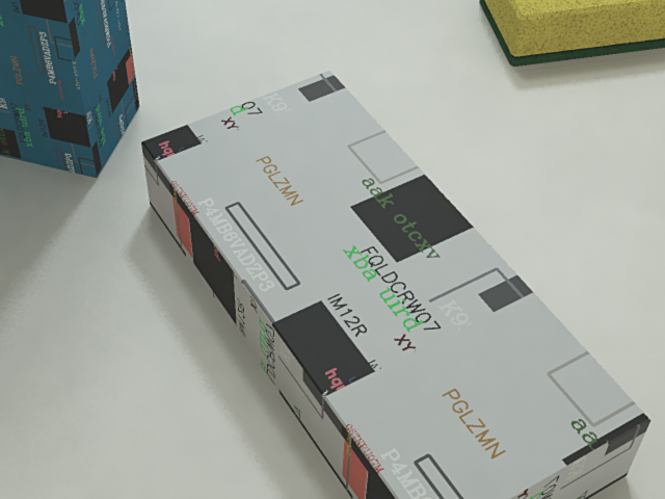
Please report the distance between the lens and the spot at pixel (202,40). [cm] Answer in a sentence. Relative to the camera, the spot at pixel (202,40) sits at a depth of 62.3 cm.
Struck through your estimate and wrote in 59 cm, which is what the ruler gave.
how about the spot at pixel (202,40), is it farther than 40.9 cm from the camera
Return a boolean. True
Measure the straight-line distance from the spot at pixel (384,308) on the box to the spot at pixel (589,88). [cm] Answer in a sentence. A string stretched from the spot at pixel (384,308) on the box to the spot at pixel (589,88) would measure 21.1 cm.
